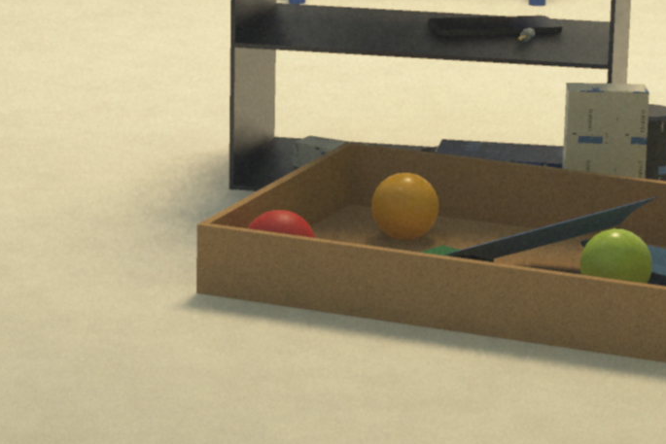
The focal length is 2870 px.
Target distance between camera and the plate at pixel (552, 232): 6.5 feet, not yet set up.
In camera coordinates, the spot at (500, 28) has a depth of 11.3 feet.
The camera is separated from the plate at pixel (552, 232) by 9.6 feet.
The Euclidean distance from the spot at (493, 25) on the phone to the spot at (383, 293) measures 2.1 feet.
